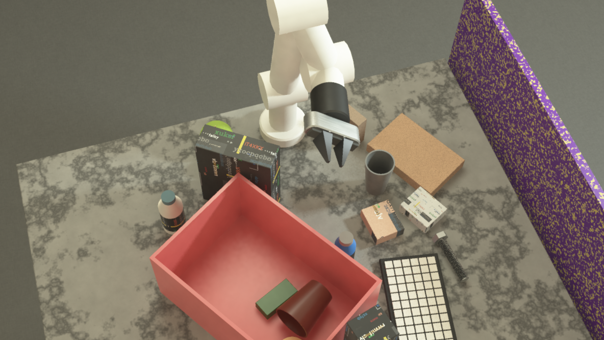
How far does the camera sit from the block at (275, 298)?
1.73 m
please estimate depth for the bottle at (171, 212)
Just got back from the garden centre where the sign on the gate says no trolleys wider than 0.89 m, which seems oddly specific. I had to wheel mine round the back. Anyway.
1.76 m
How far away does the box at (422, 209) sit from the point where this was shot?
1.85 m
